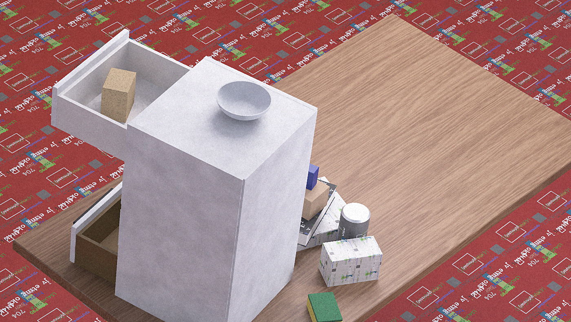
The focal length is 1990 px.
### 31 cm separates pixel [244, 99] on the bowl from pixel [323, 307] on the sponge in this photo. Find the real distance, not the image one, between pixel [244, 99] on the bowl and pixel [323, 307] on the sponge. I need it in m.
0.31 m

